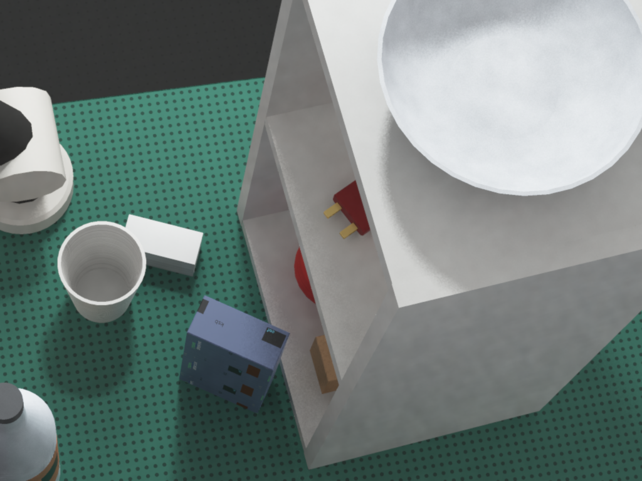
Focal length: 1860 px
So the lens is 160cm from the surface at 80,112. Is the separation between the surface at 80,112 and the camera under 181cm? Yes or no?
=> Yes
